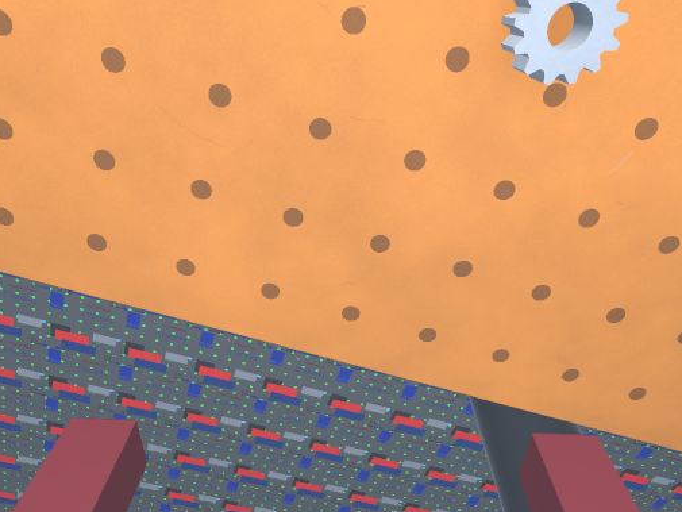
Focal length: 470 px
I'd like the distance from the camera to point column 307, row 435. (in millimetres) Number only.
1241
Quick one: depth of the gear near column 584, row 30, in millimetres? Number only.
146
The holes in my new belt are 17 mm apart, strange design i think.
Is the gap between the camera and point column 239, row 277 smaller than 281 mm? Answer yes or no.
Yes
